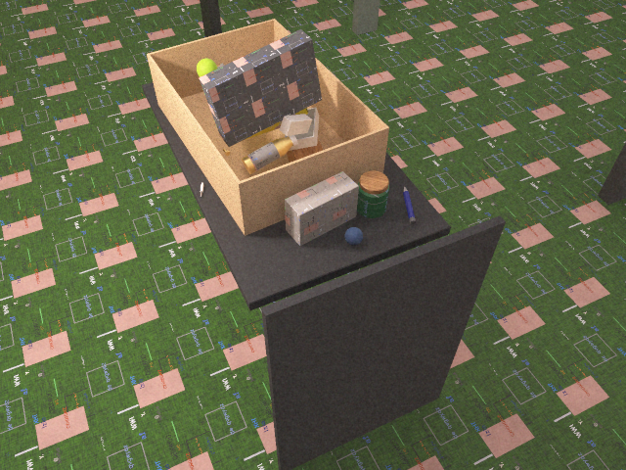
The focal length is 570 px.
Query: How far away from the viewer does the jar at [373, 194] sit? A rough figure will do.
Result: 1.4m.
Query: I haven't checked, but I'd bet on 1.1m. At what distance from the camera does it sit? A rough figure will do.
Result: 1.4m.
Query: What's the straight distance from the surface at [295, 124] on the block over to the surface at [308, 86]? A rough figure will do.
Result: 0.1m.
